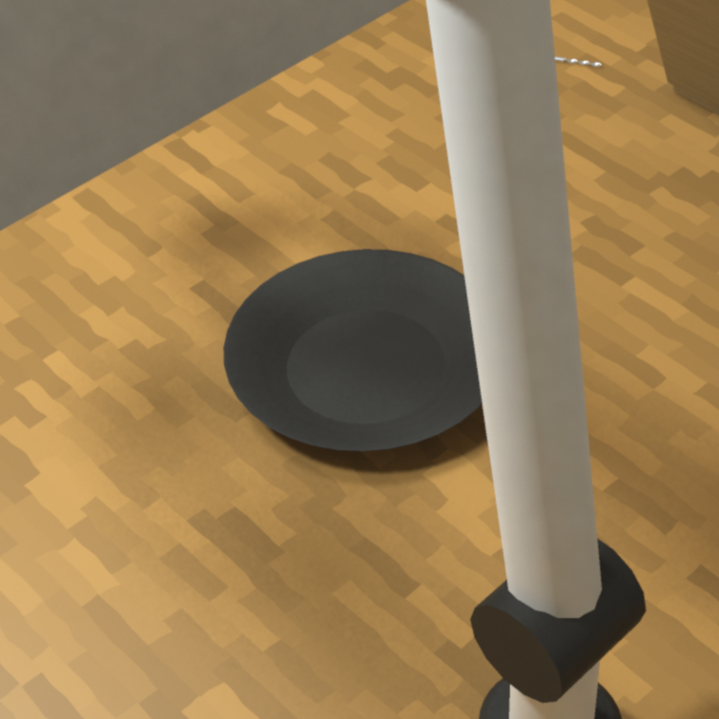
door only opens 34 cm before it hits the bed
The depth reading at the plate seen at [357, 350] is 102.6 cm.
